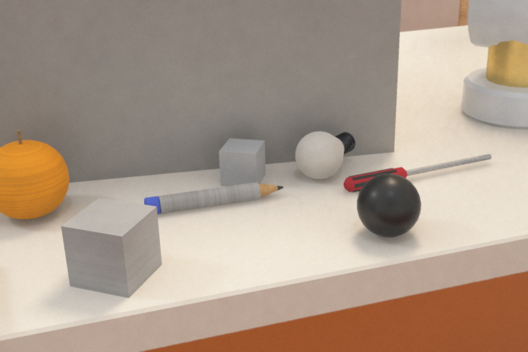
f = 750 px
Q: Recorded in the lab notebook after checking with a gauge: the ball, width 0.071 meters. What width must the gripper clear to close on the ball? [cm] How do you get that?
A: Actual size ≈ 7.1 cm (from the question)
There's nothing to calculate: the width is 7.1 cm.
